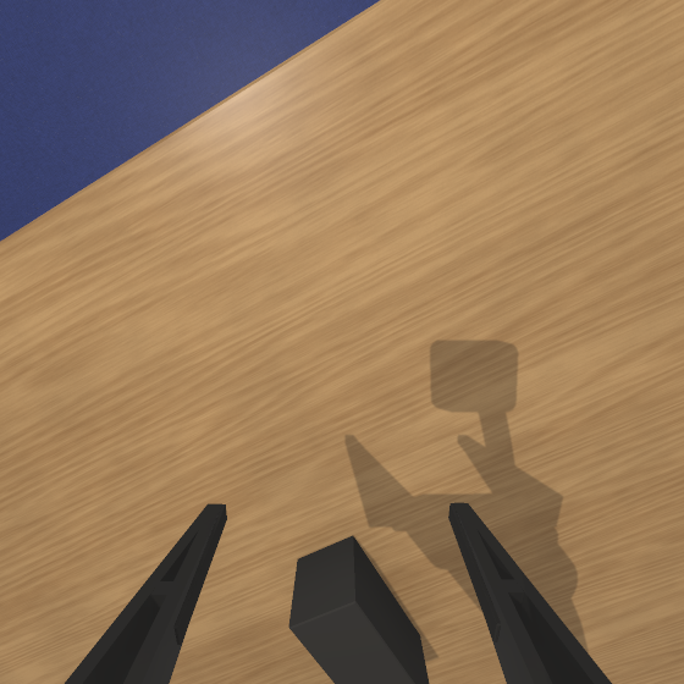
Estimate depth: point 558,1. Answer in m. 0.17m.
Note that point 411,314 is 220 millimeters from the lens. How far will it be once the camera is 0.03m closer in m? 0.19m.
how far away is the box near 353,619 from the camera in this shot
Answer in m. 0.227m.
